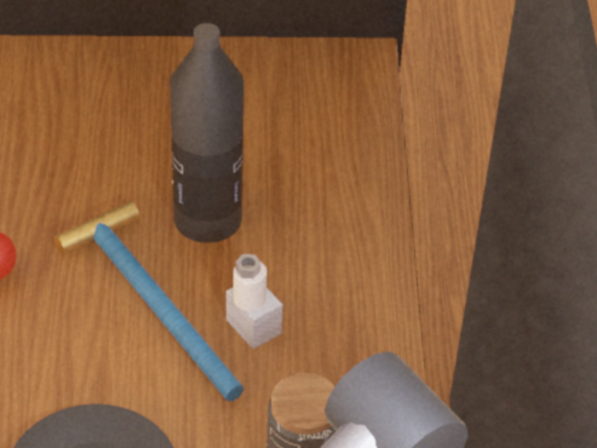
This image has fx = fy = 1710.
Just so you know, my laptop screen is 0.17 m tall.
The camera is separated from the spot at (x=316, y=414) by 1.83 m.
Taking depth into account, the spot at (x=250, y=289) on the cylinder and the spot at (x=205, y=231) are 0.18 m apart.
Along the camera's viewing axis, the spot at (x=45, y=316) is 2.07 m out.
